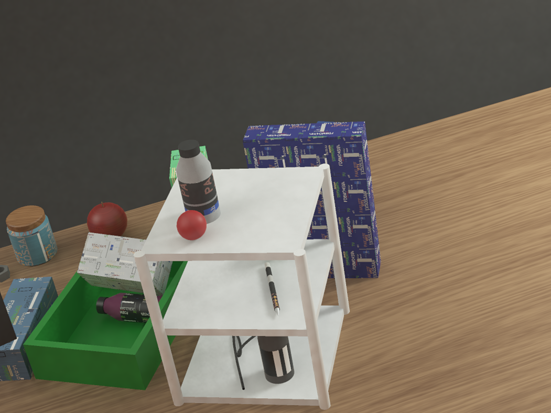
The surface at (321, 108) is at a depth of 2.51 m.
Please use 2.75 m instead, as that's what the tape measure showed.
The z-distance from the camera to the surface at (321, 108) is 2.75 m.
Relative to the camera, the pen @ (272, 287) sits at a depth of 1.75 m.
